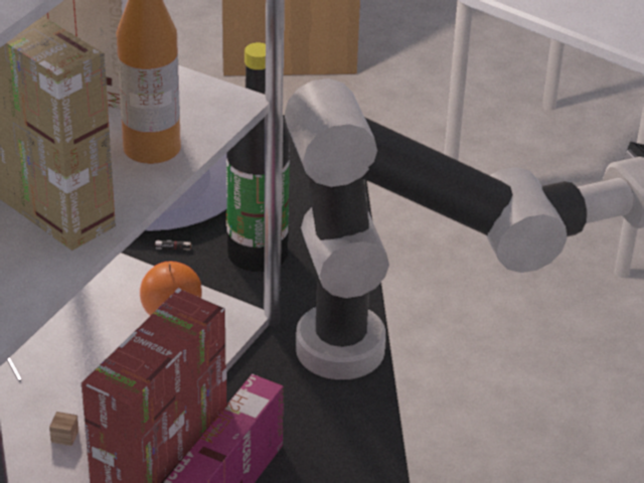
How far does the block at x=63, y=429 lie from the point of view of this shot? About 183cm.
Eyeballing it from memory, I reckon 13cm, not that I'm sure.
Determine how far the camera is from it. 183cm from the camera.
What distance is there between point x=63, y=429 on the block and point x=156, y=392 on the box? About 23cm, straight-line.
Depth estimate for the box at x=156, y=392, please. Roughly 165cm from the viewpoint.
